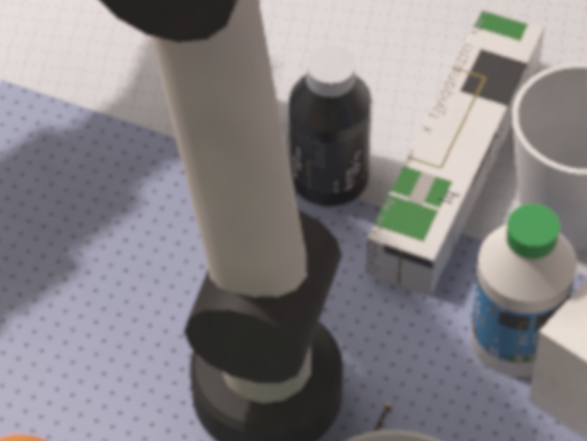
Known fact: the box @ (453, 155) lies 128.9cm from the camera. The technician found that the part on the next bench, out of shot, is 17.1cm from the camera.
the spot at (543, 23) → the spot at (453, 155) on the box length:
16.9cm.
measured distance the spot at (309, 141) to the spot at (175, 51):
32cm.
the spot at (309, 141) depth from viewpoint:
126.5cm.
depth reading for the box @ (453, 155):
128.9cm.
